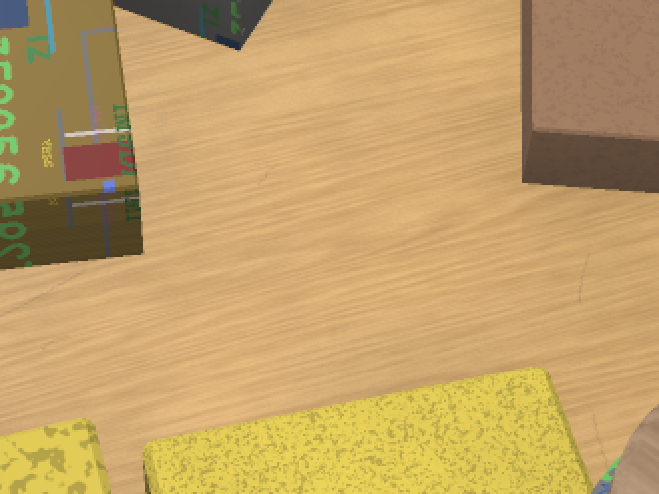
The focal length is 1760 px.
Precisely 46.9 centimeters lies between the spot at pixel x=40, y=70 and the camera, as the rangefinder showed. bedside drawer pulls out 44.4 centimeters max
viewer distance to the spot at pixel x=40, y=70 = 46.9 centimeters
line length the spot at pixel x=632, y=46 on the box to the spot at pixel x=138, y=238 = 14.8 centimeters
